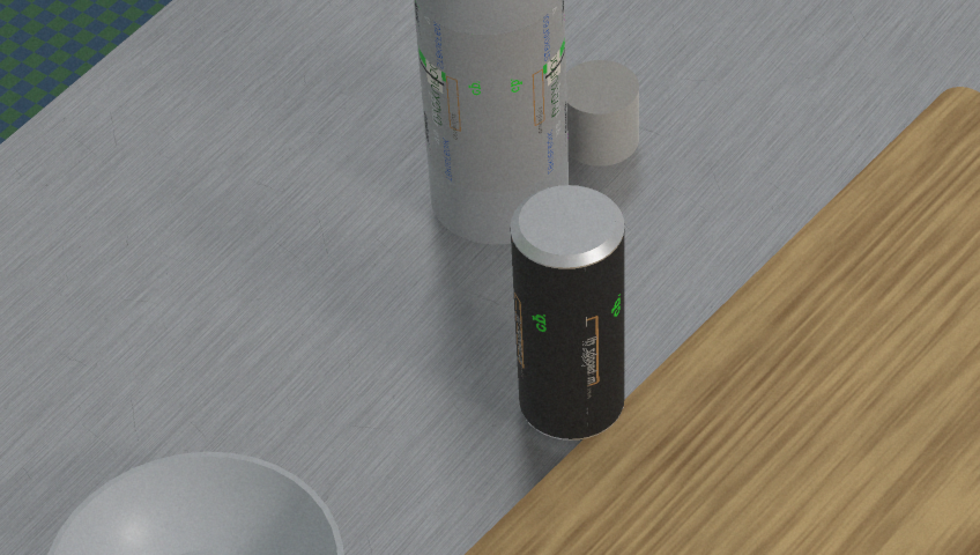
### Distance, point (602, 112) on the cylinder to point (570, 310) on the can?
approx. 208 mm

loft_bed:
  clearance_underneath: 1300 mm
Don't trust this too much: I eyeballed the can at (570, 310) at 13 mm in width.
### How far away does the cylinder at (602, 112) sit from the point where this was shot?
approx. 1280 mm

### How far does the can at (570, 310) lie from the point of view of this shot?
approx. 1101 mm

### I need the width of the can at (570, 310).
approx. 52 mm

